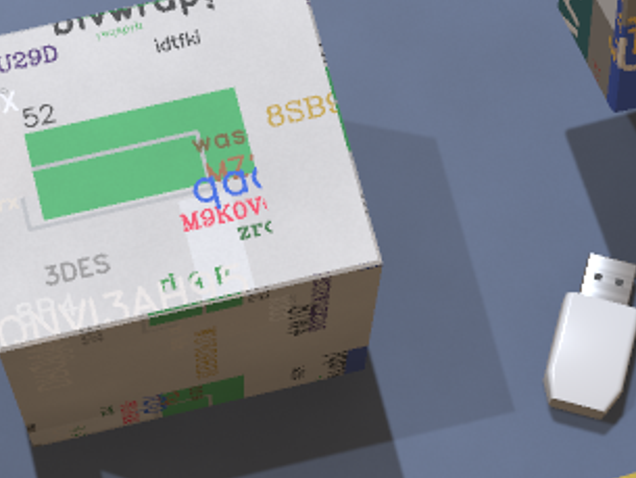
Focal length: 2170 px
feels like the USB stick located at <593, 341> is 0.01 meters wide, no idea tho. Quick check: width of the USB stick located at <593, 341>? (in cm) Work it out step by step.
Distance: about 52.6 cm
Edges: (556, 326), (633, 345)
Size in the image = sqrt((633 - 556)^2 + (345 - 326)^2) = 79 px
Physical size = distance * size in the image / focal length = 52.6 * 79 / 2170 = 1.9 cm
